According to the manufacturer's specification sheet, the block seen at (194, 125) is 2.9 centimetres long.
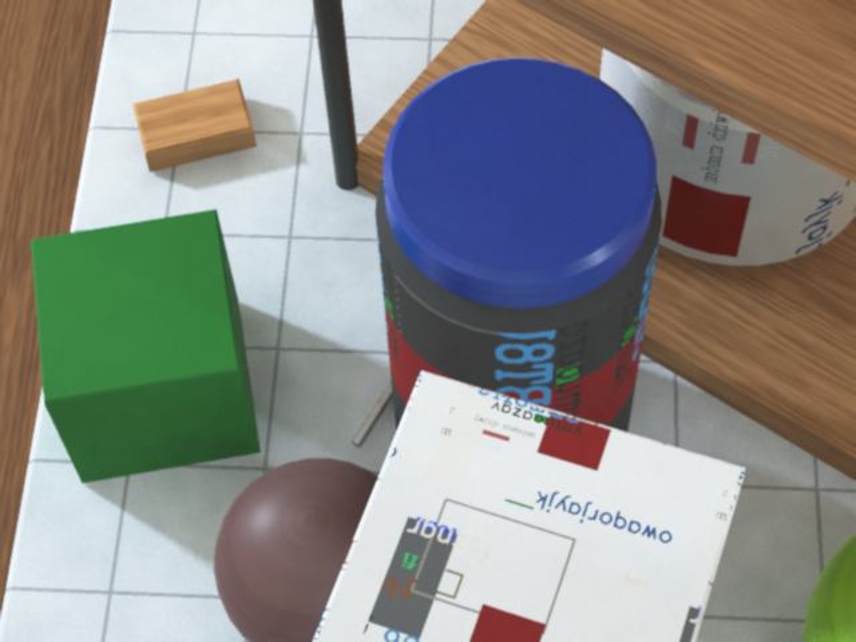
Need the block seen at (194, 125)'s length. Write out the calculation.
Actual span = 2.9 cm (given)
There's nothing to calculate: the length is 2.9 cm.
